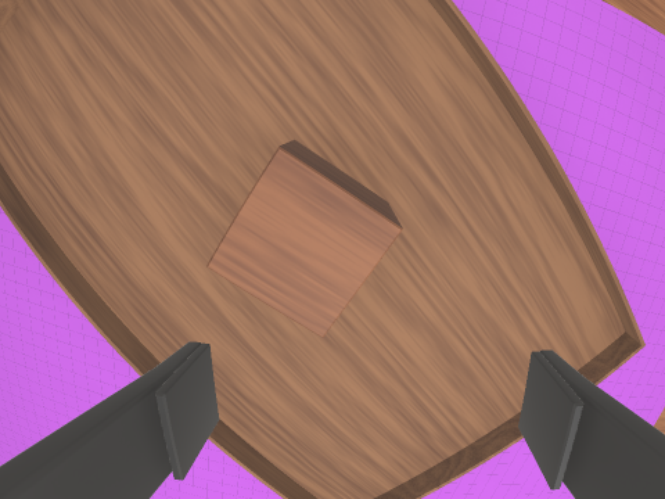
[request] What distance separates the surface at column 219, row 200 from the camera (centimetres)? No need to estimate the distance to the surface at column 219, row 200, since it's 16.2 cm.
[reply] 16.2 cm
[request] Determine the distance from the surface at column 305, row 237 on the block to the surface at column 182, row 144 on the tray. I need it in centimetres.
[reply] 7.1 cm
